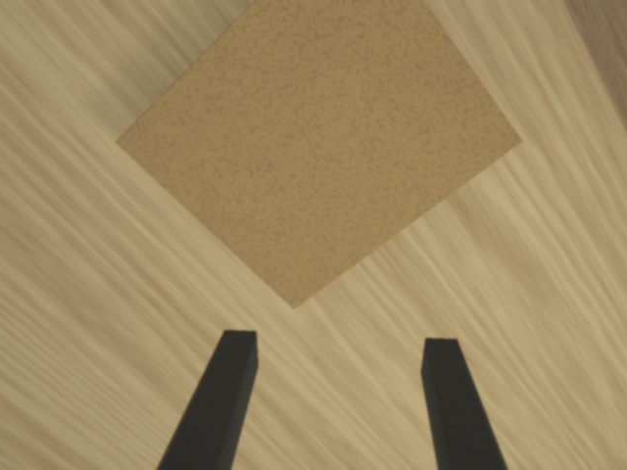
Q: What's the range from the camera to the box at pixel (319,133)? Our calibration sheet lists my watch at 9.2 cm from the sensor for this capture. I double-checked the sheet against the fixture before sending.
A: Approximately 29.5 cm.
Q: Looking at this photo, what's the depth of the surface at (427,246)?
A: Approximately 35.6 cm.
